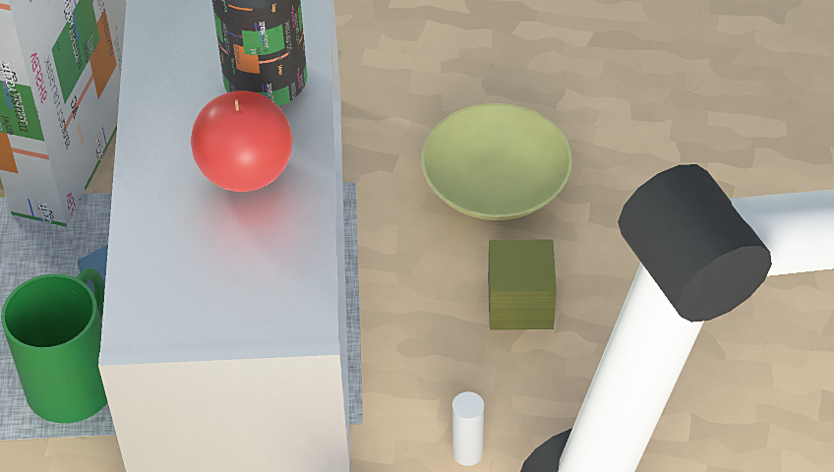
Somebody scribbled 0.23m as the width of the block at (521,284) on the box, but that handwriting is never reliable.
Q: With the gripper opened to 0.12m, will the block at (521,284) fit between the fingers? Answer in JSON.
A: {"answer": true}
